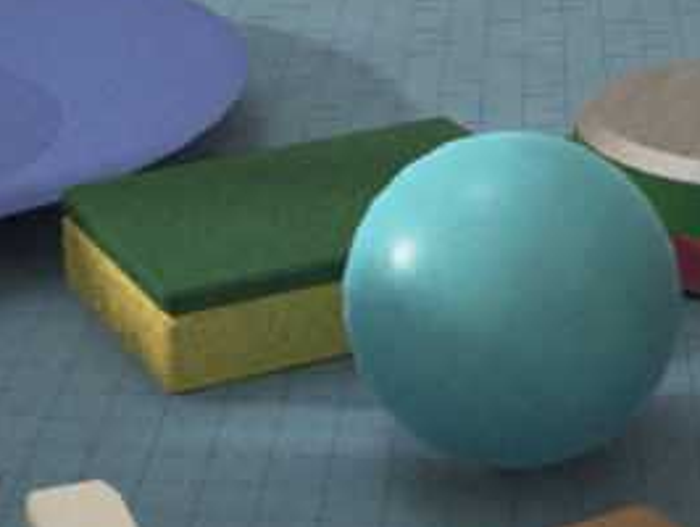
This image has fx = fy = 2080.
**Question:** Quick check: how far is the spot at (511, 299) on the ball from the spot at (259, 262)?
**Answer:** ~8.6 cm.

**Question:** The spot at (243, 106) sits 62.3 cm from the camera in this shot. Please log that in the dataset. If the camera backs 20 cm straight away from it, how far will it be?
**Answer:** 82.3 cm.

